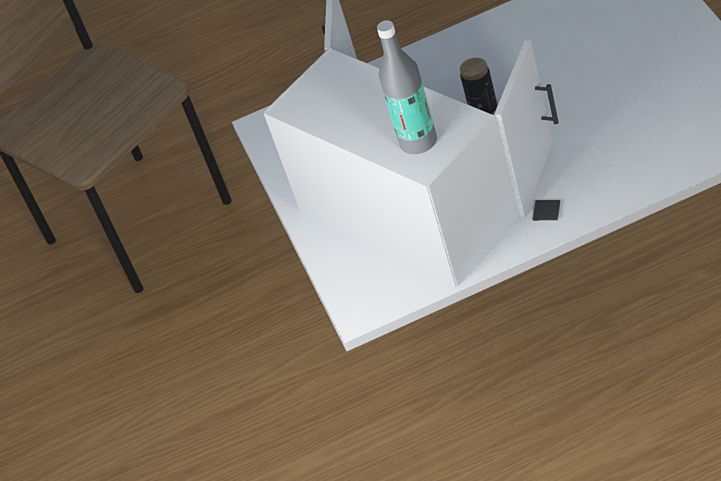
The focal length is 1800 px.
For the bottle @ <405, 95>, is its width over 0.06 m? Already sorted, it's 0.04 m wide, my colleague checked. no
